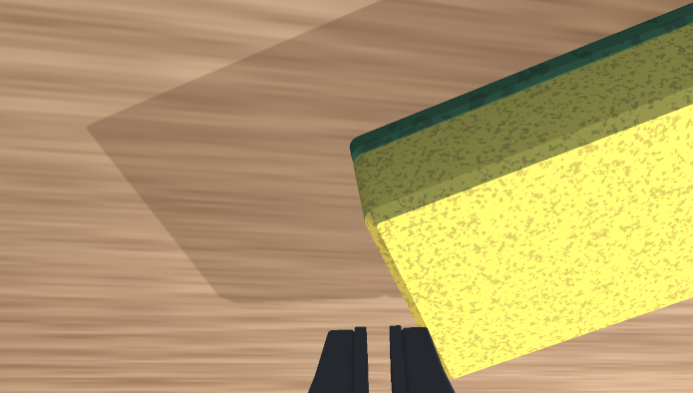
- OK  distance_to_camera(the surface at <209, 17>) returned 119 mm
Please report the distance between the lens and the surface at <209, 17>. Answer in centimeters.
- 11.9 cm
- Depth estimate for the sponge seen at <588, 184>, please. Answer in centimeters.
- ~11.6 cm
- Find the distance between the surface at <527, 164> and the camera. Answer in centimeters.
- ~11.2 cm
